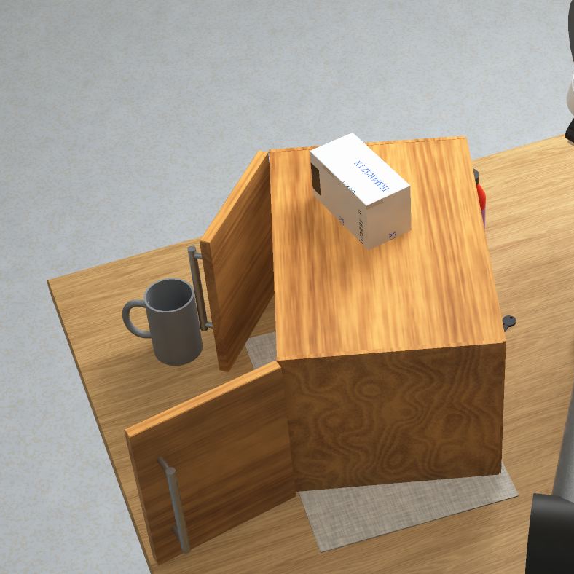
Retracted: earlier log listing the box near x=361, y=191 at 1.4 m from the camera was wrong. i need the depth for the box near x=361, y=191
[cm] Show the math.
Actual size ≈ 9.5 cm
Opposite edges: (335, 216), (386, 164)
Size in the image = √((386 - 335)² + (216 - 164)²) = 73 px
Focal length ≈ 1500 px
Distance from the camera = focal length × actual size / size in the image = 1500 × 9.5 / 73 = 195.2 cm
